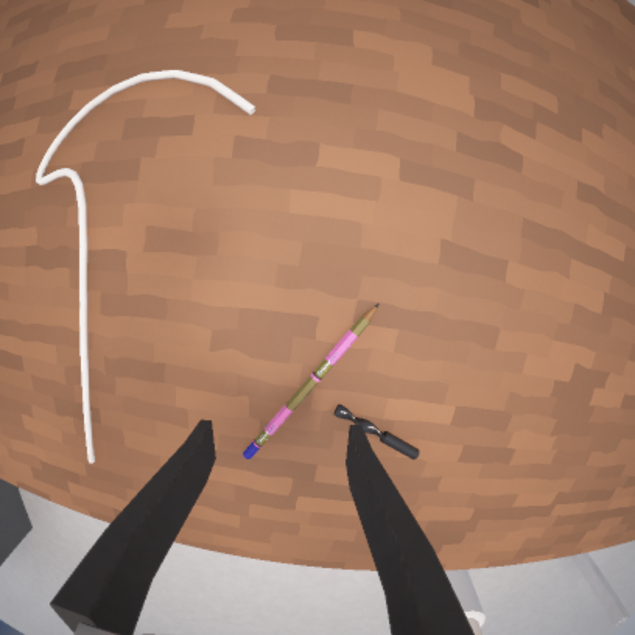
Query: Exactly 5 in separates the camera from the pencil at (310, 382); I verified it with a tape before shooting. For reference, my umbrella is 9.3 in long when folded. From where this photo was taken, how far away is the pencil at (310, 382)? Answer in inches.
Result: 5 in
